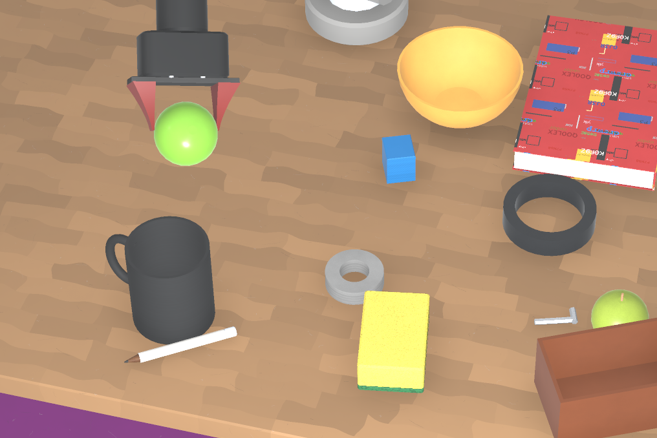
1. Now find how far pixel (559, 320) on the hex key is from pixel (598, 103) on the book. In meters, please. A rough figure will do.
0.3
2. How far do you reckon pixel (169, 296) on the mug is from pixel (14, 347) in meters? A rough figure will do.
0.2
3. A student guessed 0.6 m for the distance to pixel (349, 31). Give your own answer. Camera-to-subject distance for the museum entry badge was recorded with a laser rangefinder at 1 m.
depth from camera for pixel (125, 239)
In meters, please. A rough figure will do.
2.4
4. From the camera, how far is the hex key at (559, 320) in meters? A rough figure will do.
2.4
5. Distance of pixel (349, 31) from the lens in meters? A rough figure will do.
2.7
